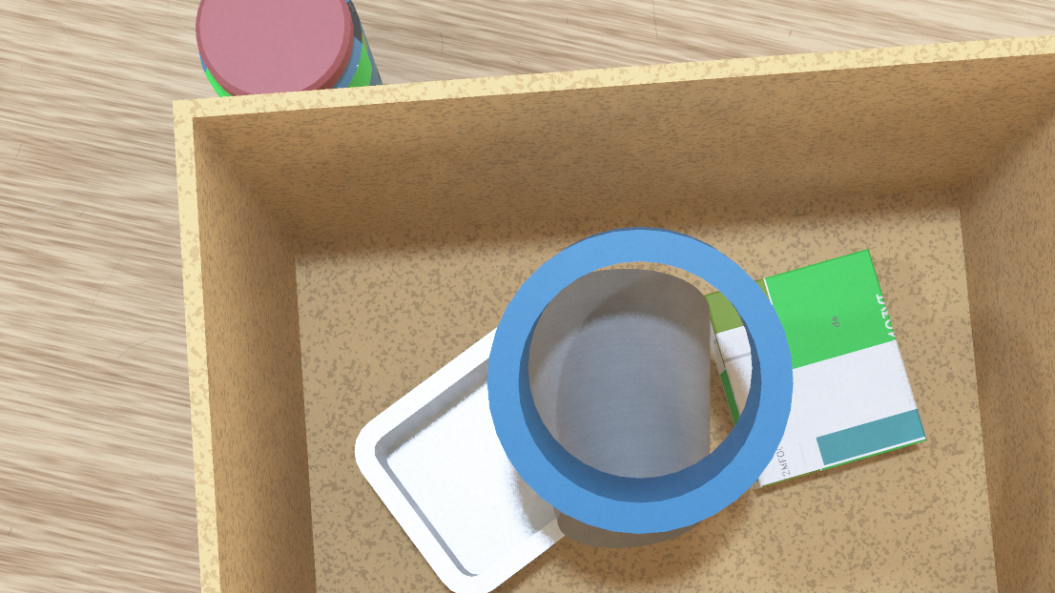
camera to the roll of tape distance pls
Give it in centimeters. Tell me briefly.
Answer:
The roll of tape has a depth from the camera of 56.5 cm.
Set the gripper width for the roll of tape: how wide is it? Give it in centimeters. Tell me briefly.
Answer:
The true width of the roll of tape is 9.5 cm.
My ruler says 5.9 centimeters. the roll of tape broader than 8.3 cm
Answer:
No.
